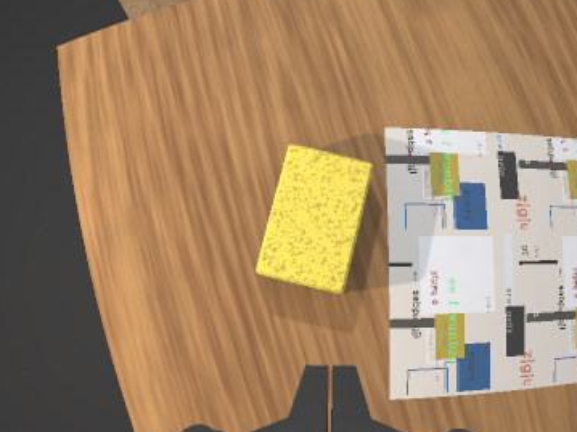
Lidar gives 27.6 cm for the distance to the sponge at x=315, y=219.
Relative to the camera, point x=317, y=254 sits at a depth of 27.3 cm.
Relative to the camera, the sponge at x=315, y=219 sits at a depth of 27.6 cm.
